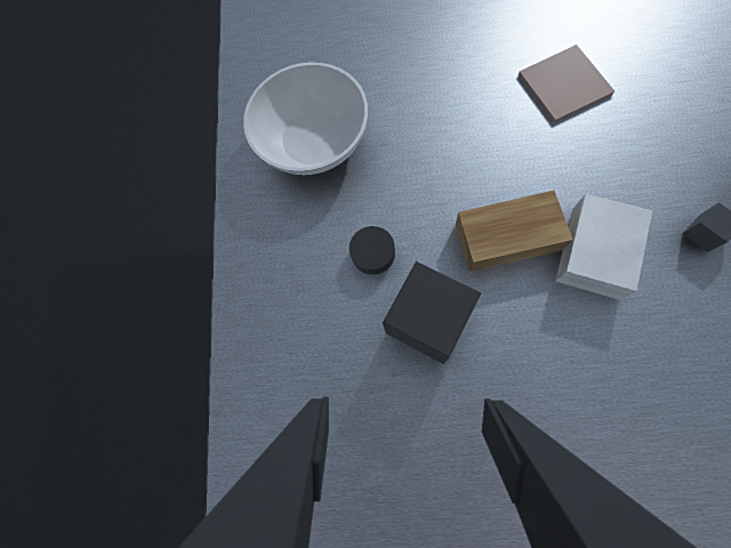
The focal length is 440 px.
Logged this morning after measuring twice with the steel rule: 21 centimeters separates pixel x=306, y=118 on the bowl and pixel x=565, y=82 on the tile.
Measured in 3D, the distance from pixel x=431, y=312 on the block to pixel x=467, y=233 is 7 centimeters.
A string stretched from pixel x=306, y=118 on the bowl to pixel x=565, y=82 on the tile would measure 21 centimeters.
